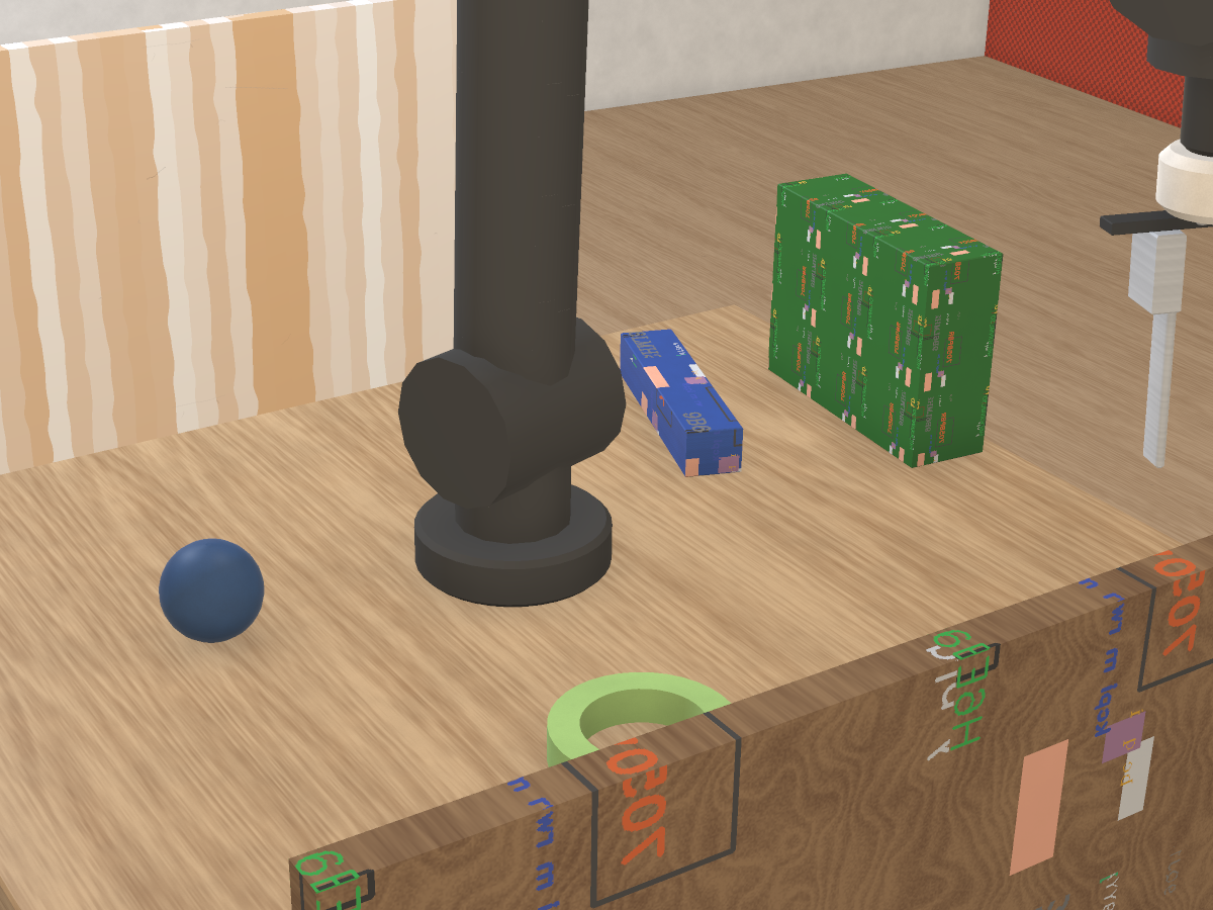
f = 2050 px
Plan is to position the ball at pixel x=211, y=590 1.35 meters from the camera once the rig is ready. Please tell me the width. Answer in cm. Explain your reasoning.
Distance from the camera ≈ 129.9 cm
Endpoints: (159, 590), (264, 590)
Size in pixels = 264 - 159 = 105 px
Real size = distance from the camera * size in pixels / focal length = 129.9 * 105 / 2050 = 6.7 cm
